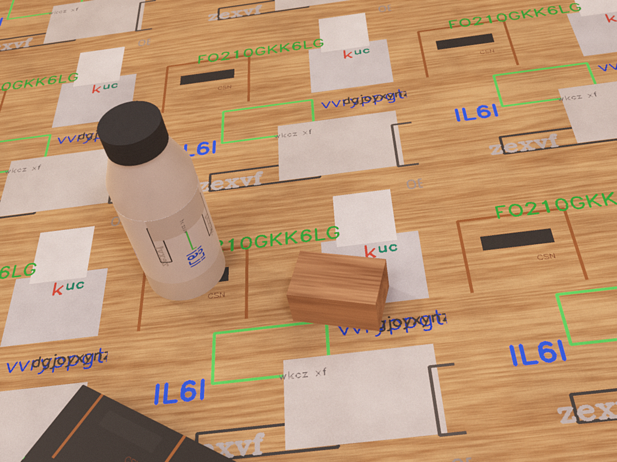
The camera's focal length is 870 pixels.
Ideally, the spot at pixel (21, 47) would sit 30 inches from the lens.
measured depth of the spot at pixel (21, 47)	25 inches
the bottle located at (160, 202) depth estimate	16 inches
